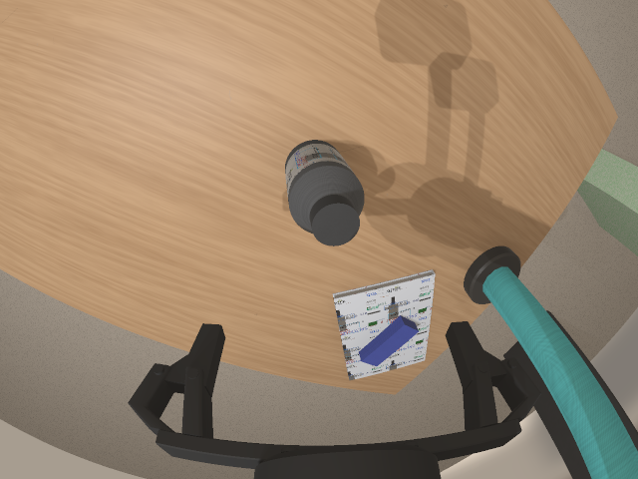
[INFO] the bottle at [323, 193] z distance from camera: 19.4 cm.
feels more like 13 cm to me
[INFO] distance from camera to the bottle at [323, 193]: 19.4 cm.
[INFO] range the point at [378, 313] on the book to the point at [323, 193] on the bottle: 23.7 cm.
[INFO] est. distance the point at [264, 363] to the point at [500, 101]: 45.3 cm.
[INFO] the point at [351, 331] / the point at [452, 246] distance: 16.9 cm.
